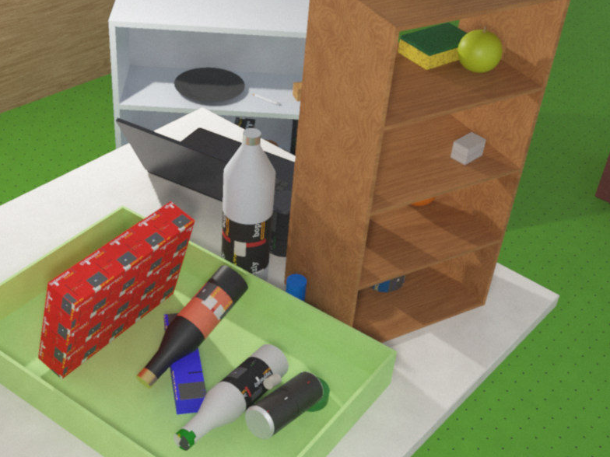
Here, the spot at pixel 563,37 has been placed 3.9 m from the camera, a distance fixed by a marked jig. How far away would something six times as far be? Going by the figure you gave, it's 23.4 m.
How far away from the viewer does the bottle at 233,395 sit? The camera is 1.08 m from the bottle at 233,395.
